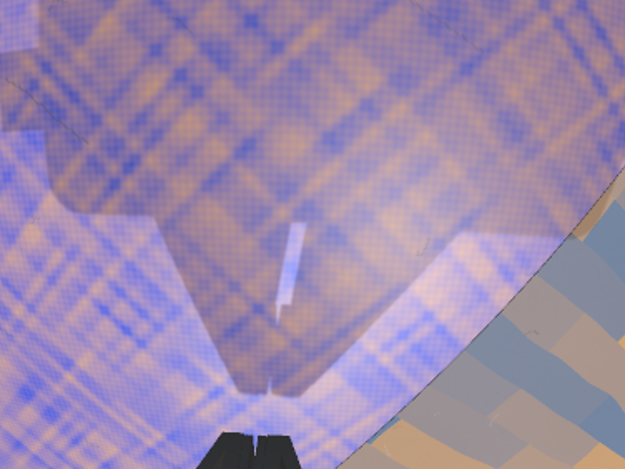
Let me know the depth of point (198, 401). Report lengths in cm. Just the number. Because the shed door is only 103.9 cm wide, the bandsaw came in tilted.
9.7
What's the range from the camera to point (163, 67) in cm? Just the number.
7.4
